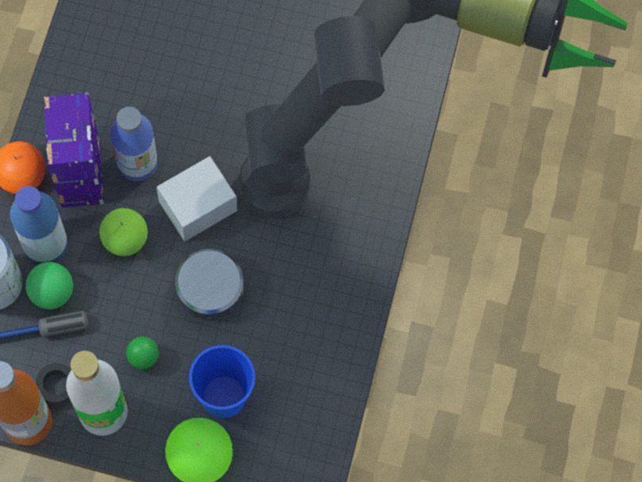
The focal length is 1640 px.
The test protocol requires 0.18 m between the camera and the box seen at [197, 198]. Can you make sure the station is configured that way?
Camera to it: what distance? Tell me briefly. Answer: 2.05 m, roughly.
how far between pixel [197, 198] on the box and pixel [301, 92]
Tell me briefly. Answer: About 0.27 m, straight-line.
